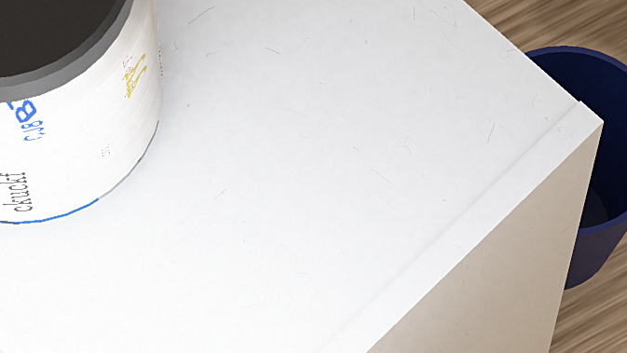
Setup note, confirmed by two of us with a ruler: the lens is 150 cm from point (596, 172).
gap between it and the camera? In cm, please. 150 cm
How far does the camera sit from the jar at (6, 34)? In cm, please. around 85.2 cm
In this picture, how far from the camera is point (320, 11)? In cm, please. around 97.2 cm
